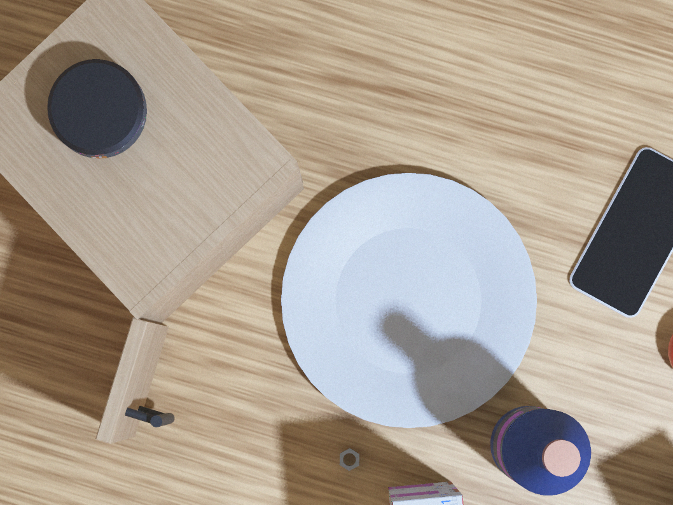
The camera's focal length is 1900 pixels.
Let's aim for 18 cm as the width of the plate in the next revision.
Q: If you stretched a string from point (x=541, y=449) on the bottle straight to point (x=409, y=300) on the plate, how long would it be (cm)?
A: 31
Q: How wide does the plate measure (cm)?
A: 25
